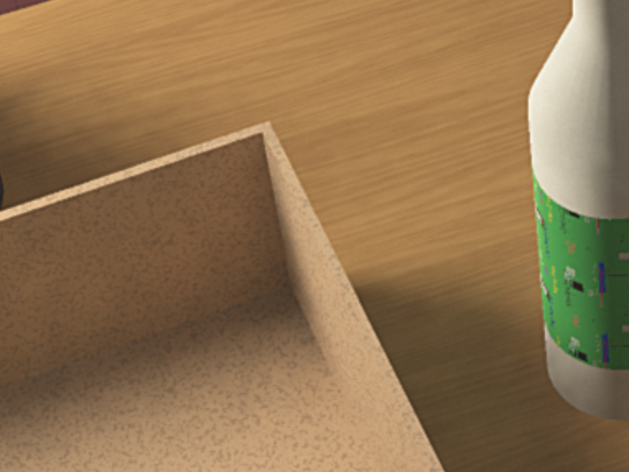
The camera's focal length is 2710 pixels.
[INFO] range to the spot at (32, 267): 52 in.
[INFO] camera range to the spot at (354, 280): 55 in.
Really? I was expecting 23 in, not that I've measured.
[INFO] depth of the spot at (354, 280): 55 in.
